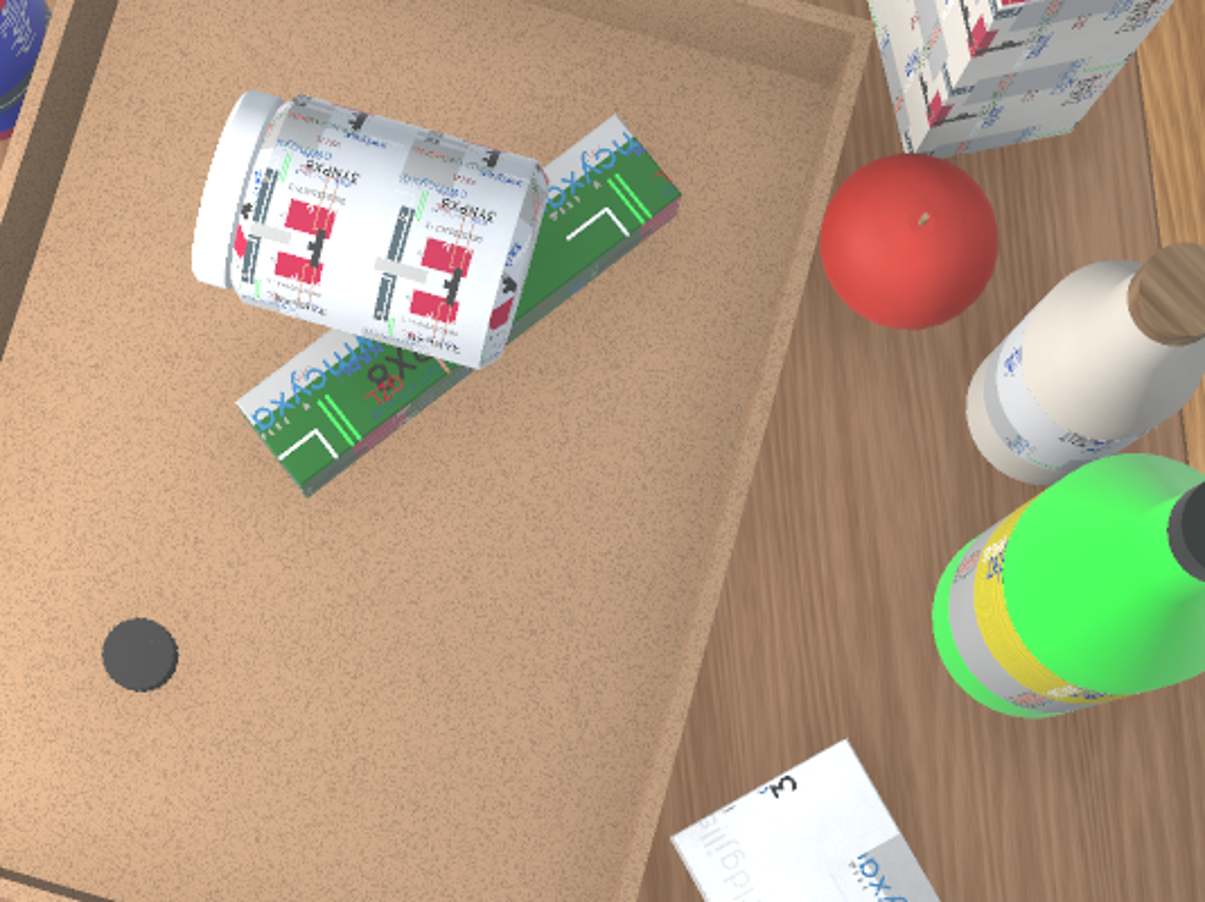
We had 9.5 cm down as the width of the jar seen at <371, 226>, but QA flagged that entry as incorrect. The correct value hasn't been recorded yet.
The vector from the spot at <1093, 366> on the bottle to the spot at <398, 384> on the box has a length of 26.9 cm.
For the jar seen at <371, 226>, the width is 7.8 cm.
